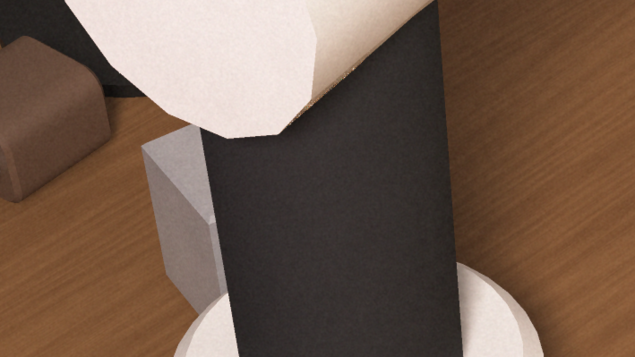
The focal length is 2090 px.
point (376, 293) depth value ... 37.1 cm
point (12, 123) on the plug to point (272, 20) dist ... 19.7 cm
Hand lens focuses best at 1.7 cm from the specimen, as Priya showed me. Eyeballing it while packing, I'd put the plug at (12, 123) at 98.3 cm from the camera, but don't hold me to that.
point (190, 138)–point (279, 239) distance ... 10.1 cm
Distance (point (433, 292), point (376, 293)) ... 1.4 cm
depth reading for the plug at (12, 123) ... 49.9 cm
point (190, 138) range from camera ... 46 cm
